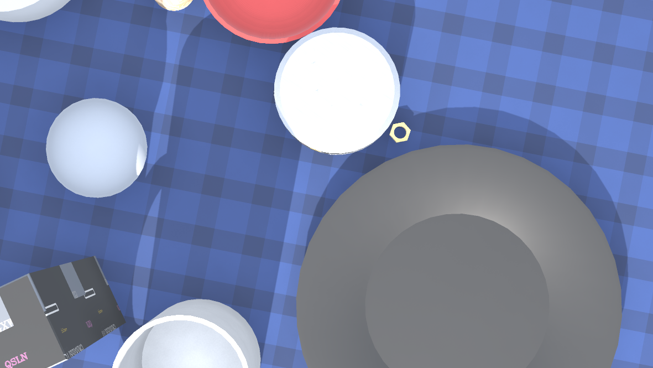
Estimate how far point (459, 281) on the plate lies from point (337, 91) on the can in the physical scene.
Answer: My estimate is 158 mm.
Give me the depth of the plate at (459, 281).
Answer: It's 826 mm away.
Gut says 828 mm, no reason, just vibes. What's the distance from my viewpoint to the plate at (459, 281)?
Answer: Somewhere near 826 mm.
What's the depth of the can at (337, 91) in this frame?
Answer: The camera is 796 mm from the can at (337, 91).
